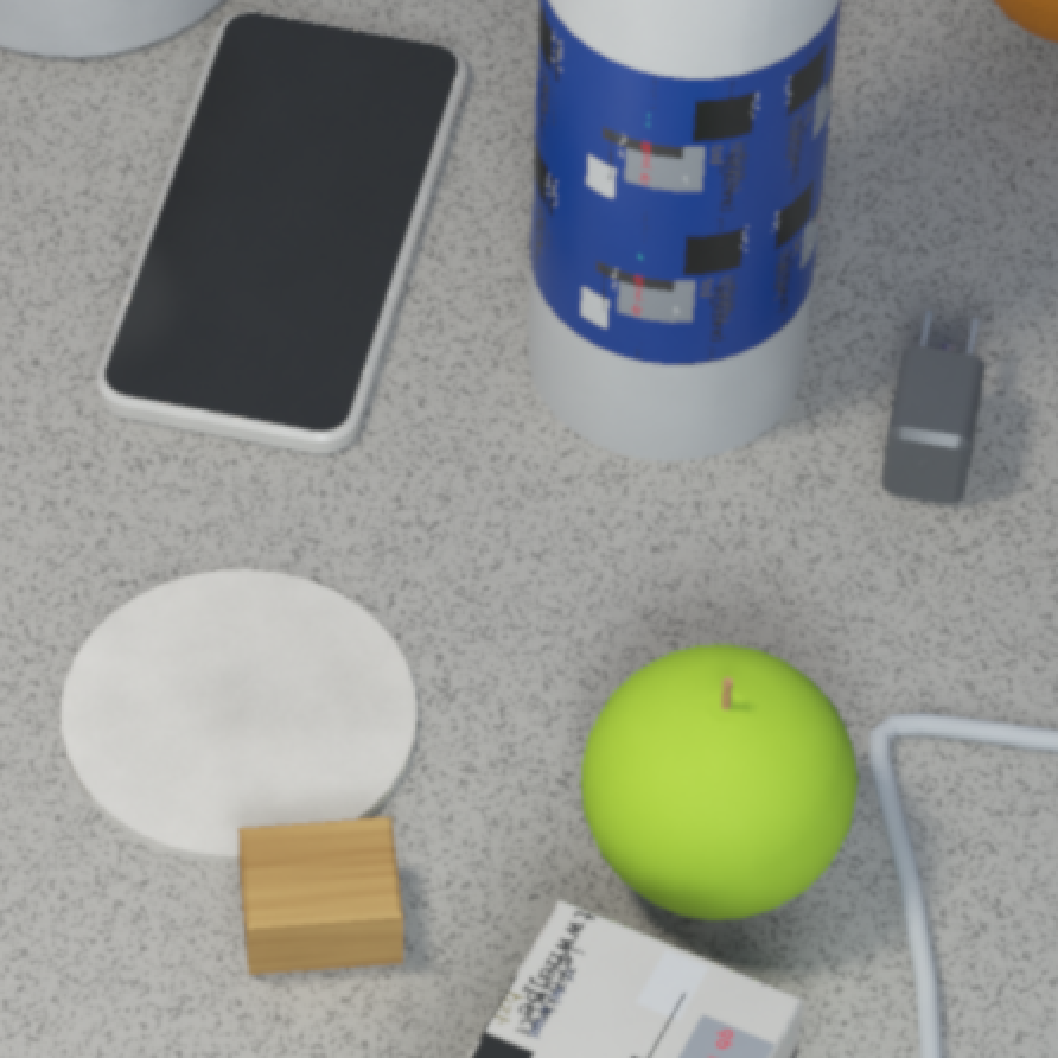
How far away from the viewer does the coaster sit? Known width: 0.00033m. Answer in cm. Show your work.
0.00033m can't be right, so I'll go by the picture.
Real span: about 9.2 cm
Edges: (71, 770), (400, 652)
Span in pixels = sqrt((400 - 71)^2 + (770 - 652)^2) = 350 px
Focal length: about 5480 px
Depth = focal length * real span / span in pixels = 5480 * 9.2 / 350 = 144.0 cm
